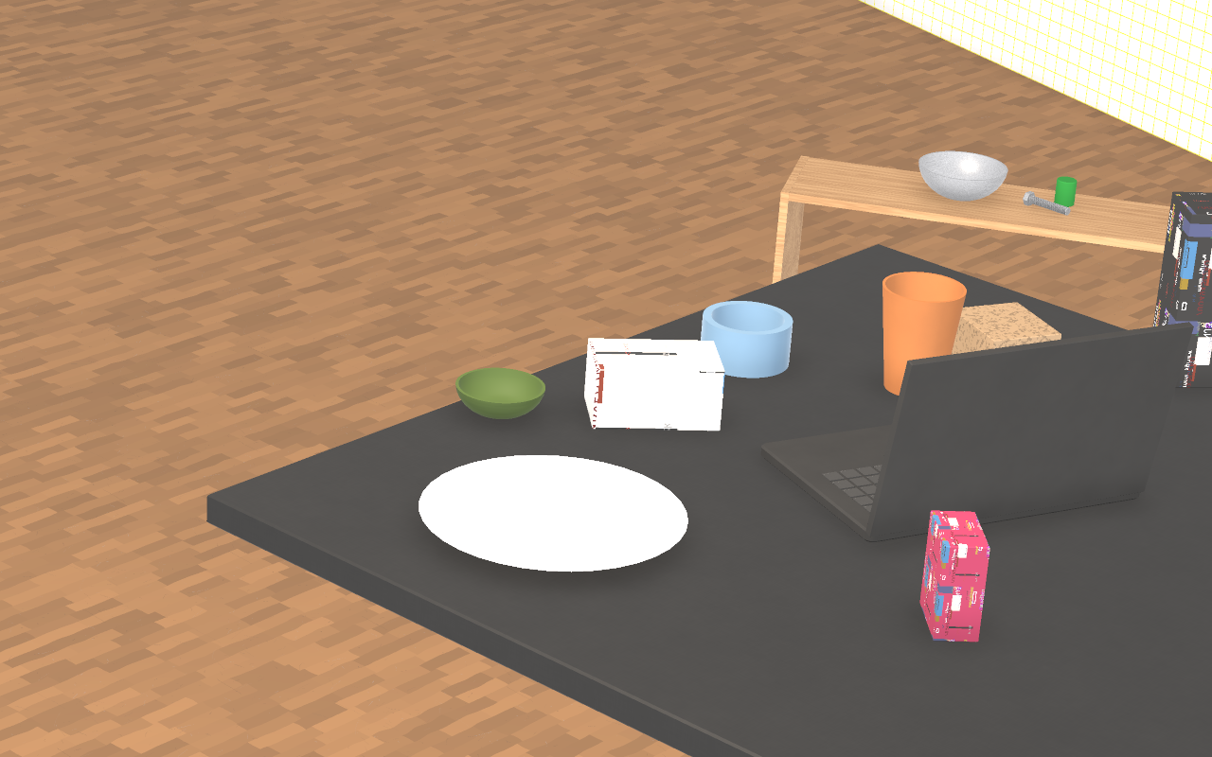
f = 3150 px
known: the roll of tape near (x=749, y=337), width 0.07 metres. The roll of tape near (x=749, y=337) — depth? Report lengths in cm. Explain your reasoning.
Real span = 7.0 cm (given)
Edges: (701, 339), (791, 339)
Span in pixels = 791 - 701 = 90 px
Depth = focal length · real span / span in pixels = 3150 · 7.0 / 90 = 245.0 cm
